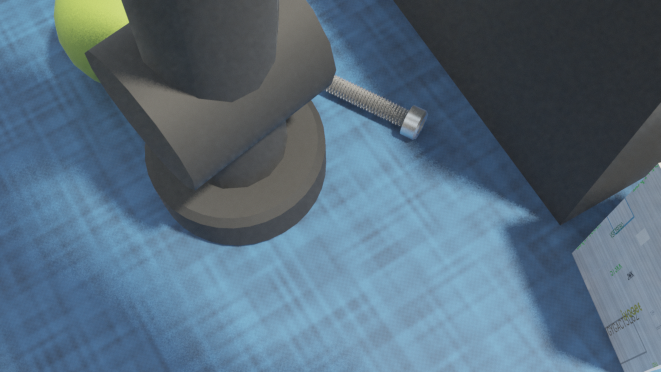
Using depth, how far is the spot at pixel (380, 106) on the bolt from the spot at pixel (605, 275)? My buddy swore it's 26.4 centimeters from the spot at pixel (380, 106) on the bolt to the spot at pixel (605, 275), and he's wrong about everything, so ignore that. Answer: around 15.3 centimeters
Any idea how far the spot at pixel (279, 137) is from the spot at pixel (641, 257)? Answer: around 17.8 centimeters
